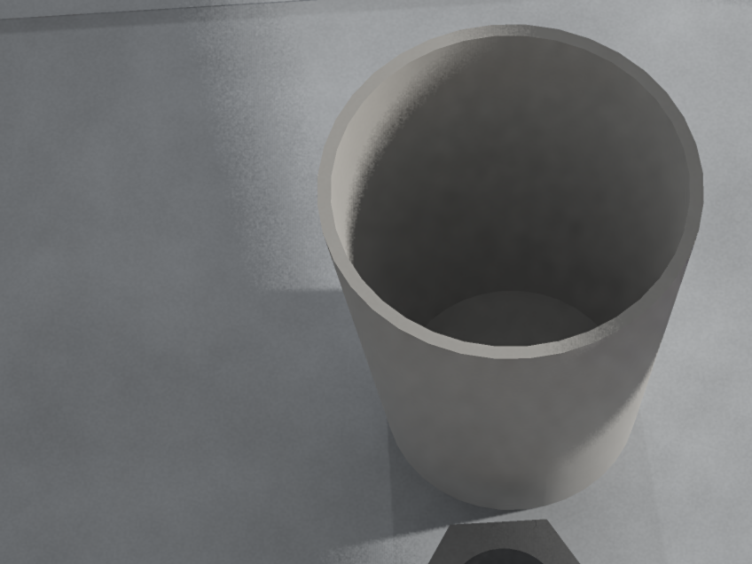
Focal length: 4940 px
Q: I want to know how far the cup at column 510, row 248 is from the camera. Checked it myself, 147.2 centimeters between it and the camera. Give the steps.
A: Distance = 147.2 cm, as given
Answer: 147.2 cm
